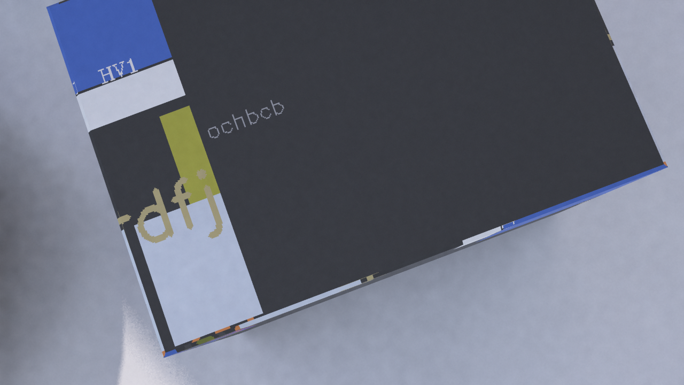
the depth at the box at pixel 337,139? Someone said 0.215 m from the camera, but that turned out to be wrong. 0.158 m
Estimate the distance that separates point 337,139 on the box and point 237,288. 0.036 m
